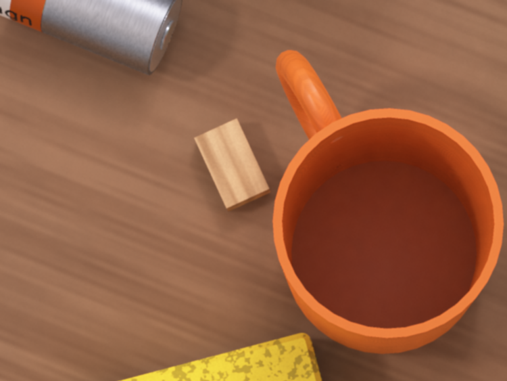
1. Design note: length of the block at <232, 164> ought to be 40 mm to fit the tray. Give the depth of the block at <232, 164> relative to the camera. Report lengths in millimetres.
774
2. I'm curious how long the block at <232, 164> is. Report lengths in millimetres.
31
